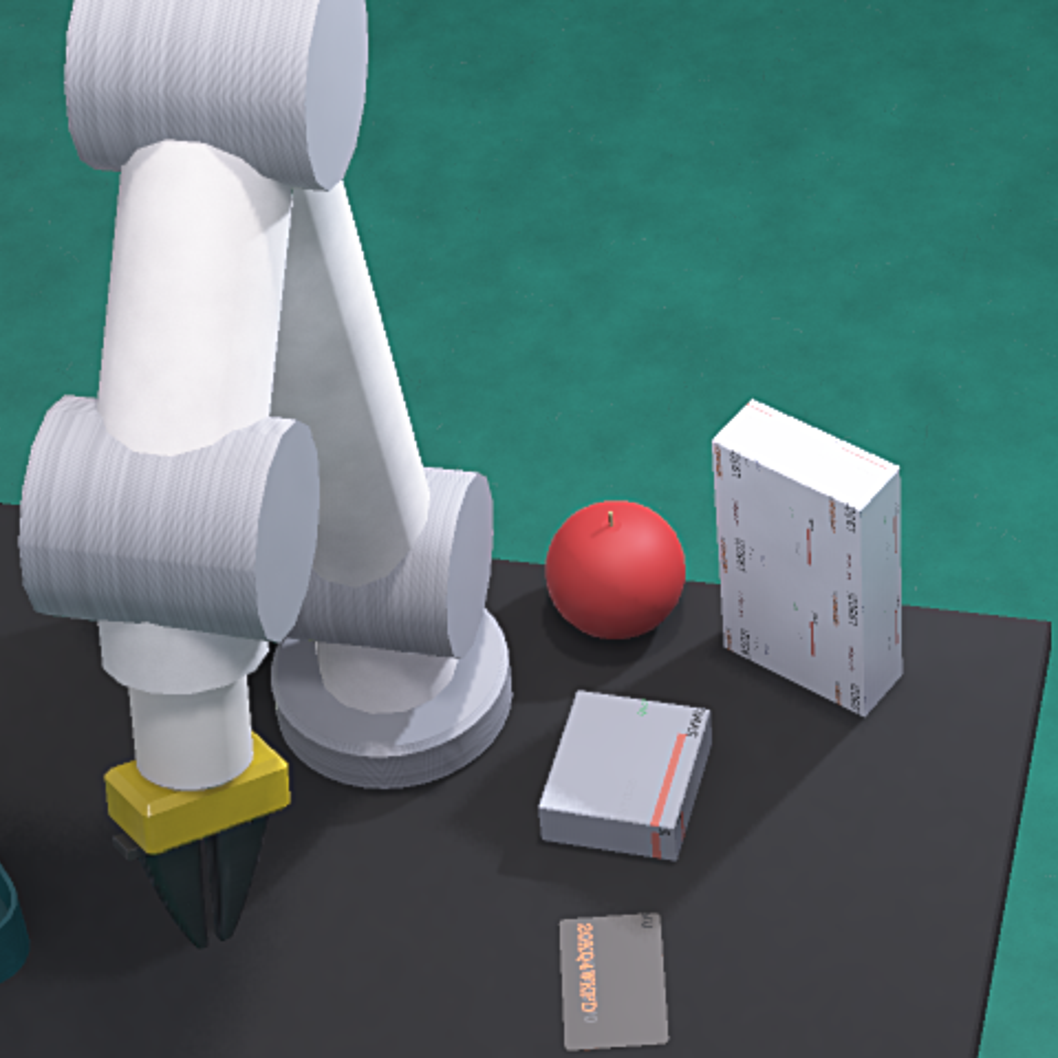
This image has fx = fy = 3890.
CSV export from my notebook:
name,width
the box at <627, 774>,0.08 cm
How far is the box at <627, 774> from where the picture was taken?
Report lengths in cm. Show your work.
0.08 cm can't be right, so I'll go by the picture.
Actual size ≈ 7.9 cm
Opposite edges: (554, 763), (698, 786)
Size in pixels = sqrt((698 - 554)^2 + (786 - 763)^2) = 146 px
Distance = focal length * actual size / size in pixels = 3890 * 7.9 / 146 = 210.5 cm
